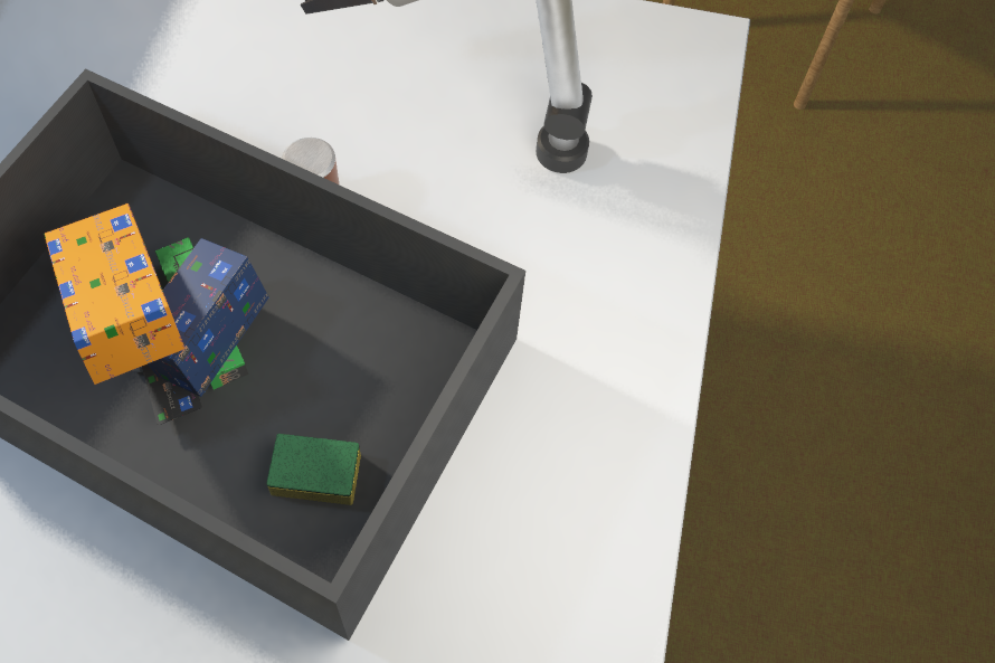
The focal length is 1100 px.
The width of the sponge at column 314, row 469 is 0.07 m.
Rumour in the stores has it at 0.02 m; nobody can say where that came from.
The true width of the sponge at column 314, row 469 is 0.07 m.
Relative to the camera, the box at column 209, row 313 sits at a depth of 1.23 m.
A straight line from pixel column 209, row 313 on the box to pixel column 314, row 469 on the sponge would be 0.21 m long.
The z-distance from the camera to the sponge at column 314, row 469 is 1.22 m.
